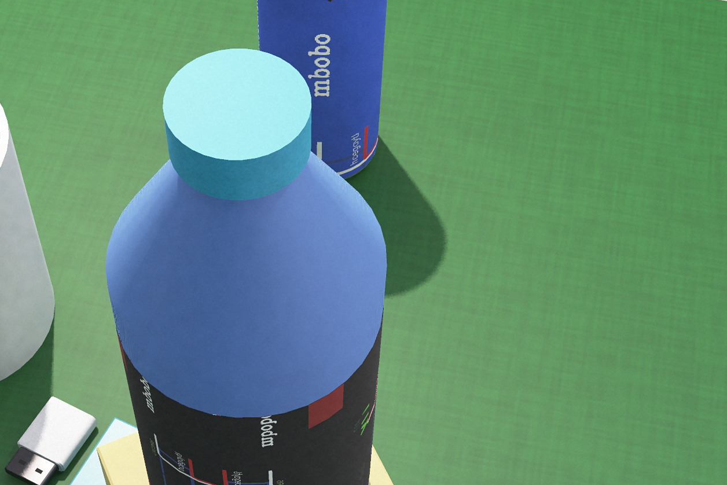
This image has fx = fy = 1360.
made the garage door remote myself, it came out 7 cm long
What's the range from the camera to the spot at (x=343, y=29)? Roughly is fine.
approximately 54 cm
